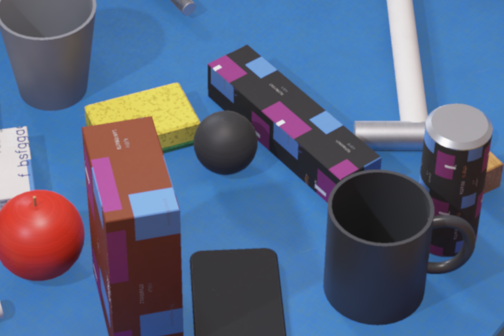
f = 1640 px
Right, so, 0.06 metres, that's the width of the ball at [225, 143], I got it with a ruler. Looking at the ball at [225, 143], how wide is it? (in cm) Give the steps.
True size ~ 6.0 cm (from the question)
No estimate is needed, so the answer is 6.0 cm.
